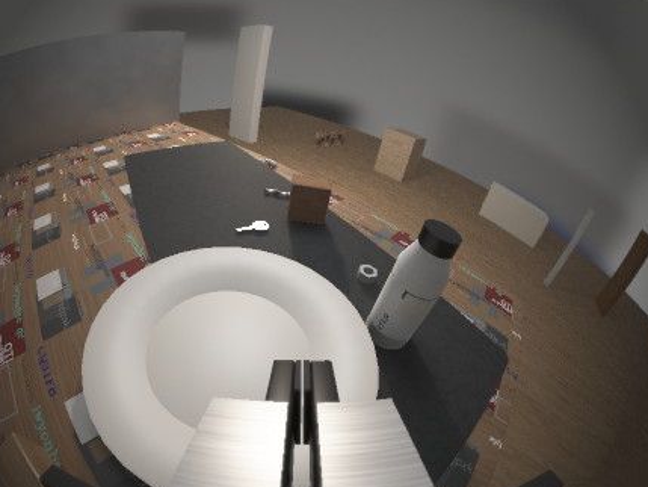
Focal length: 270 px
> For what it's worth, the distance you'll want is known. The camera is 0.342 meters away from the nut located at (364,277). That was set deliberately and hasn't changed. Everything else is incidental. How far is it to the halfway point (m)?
Going by the figure you gave, it's 0.171 meters.
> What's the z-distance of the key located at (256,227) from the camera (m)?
Depth: 0.388 meters.
